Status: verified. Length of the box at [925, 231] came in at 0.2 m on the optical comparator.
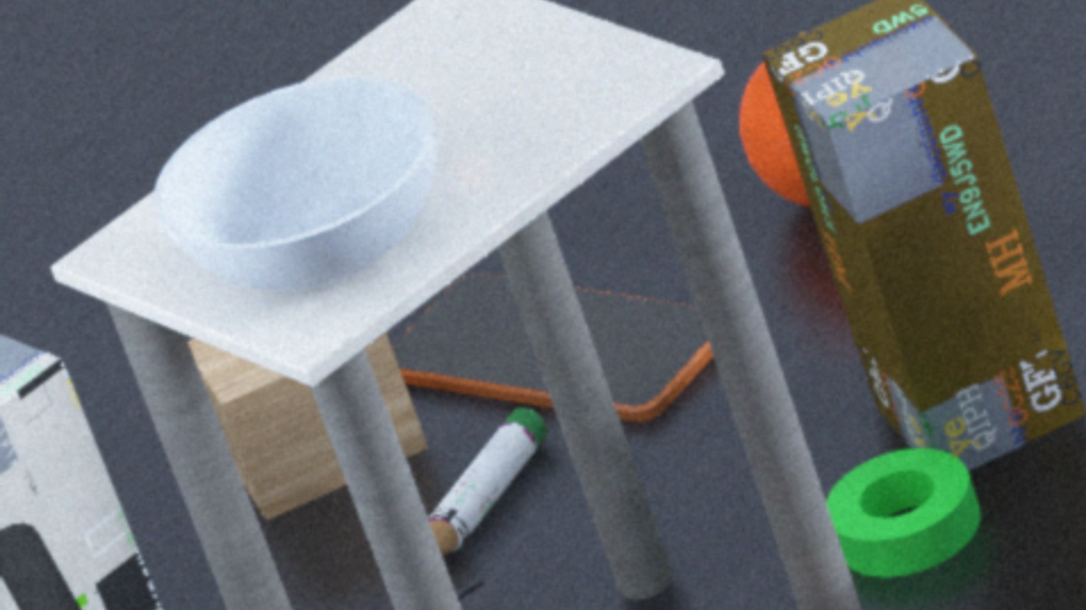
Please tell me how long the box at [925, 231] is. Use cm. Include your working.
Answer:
Real span: about 20.0 cm (given)
Answer: 20.0 cm
